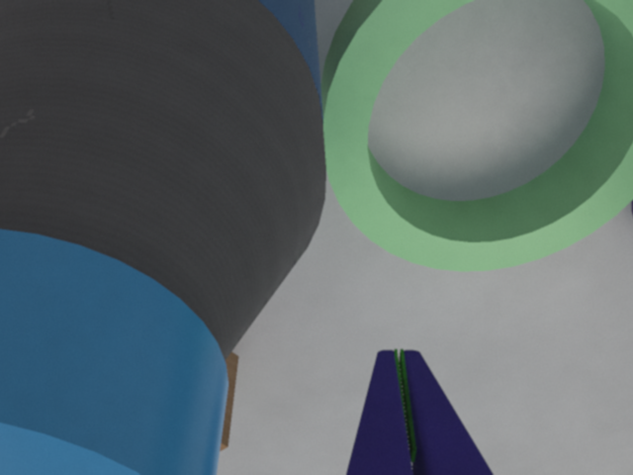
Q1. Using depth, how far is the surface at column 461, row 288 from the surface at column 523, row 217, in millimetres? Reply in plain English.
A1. The surface at column 461, row 288 and the surface at column 523, row 217 are 50 mm apart.

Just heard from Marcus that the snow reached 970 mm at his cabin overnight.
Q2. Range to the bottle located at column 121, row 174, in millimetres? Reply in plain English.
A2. The z-distance from the camera to the bottle located at column 121, row 174 is 42 mm.

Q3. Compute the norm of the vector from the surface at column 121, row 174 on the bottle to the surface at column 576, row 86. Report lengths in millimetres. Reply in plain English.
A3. Straight-line distance, the surface at column 121, row 174 on the bottle to the surface at column 576, row 86: 159 mm.

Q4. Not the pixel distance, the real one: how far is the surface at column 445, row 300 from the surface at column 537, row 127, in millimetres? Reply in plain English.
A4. In the real scene, the surface at column 445, row 300 and the surface at column 537, row 127 are separated by 80 mm, point to point.

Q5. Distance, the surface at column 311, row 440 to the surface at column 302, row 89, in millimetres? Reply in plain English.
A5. A string stretched from the surface at column 311, row 440 to the surface at column 302, row 89 would measure 250 mm.

